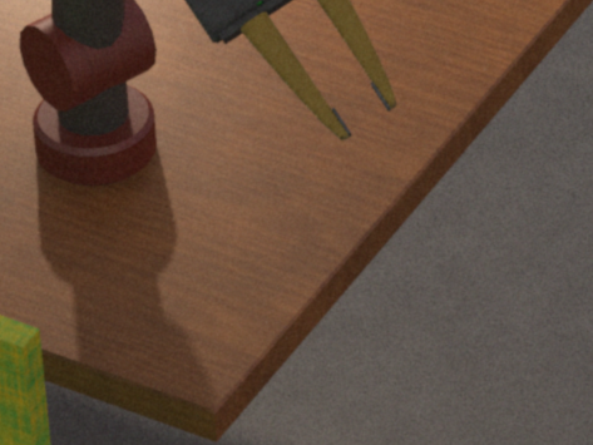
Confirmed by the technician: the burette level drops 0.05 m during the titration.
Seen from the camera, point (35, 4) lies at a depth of 4.05 m.
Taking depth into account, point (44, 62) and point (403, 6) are 0.33 m apart.
